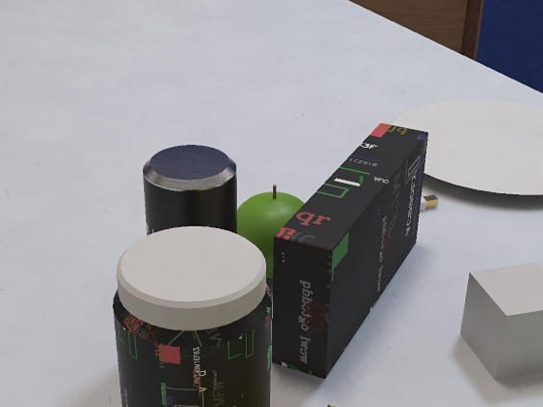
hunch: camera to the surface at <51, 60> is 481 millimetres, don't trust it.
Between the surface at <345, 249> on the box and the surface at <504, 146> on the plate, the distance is 371 millimetres.
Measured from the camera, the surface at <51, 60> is 1042 millimetres away.
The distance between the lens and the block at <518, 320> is 537 millimetres.
